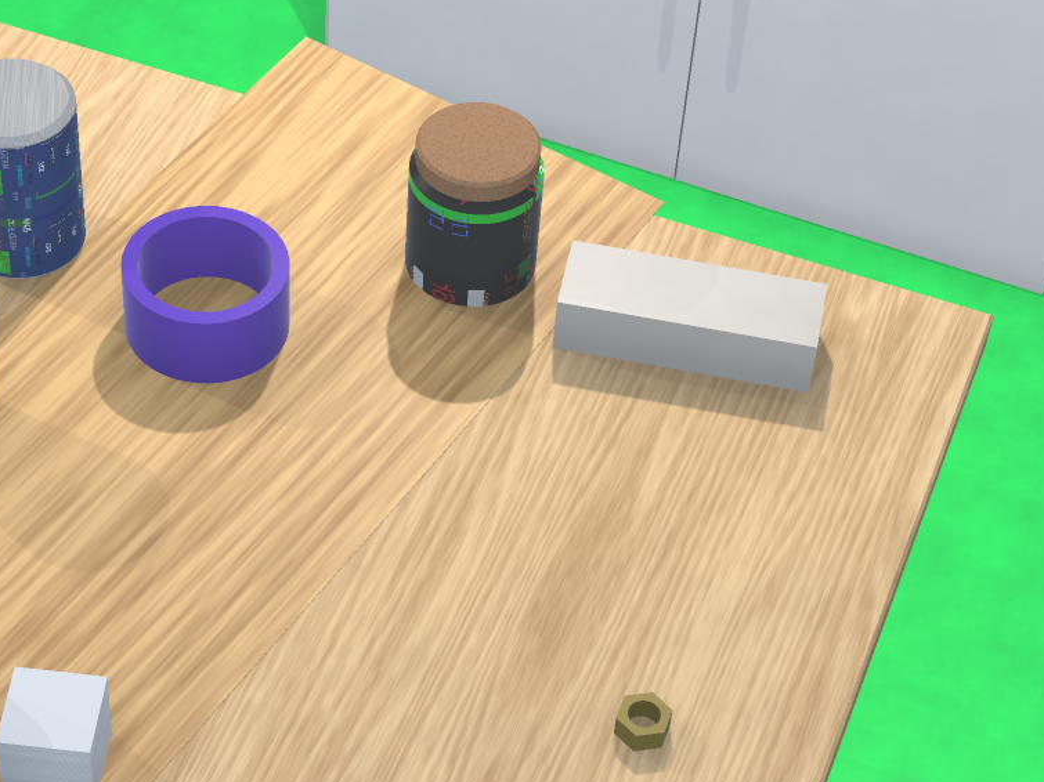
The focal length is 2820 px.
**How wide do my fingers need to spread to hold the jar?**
roughly 7 cm

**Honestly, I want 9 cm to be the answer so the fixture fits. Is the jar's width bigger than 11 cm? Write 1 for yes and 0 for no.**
0

